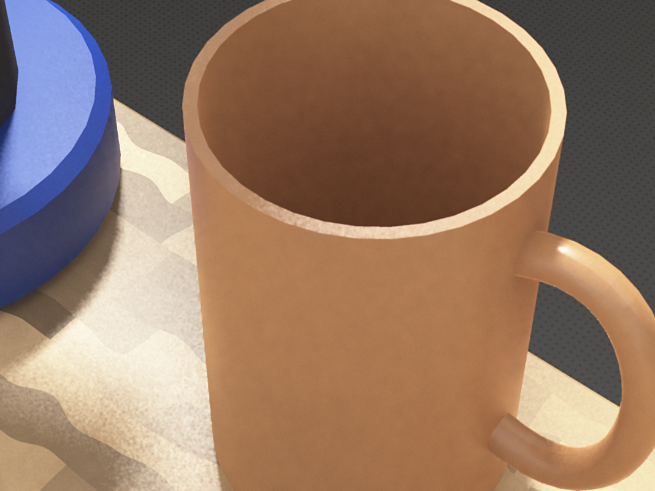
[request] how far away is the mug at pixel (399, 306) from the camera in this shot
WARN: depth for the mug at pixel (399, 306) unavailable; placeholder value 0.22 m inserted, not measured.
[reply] The depth is 0.295 m.
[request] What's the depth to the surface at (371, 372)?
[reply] About 0.31 m from the camera.
